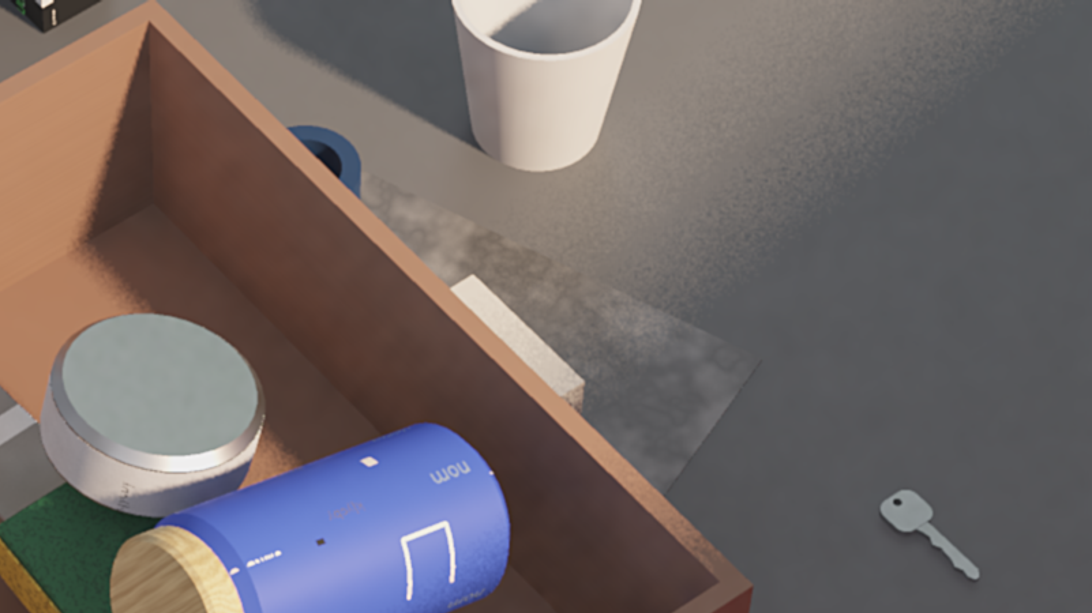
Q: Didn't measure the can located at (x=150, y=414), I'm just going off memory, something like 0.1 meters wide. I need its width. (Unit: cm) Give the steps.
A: Distance ≈ 166.7 cm
Opposite edges: (46, 389), (256, 442)
Apparent span = √((256 - 46)² + (442 - 389)²) = 217 px
Focal length ≈ 4310 px
Actual span = distance · apparent span / focal length = 166.7 · 217 / 4310 = 8.4 cm
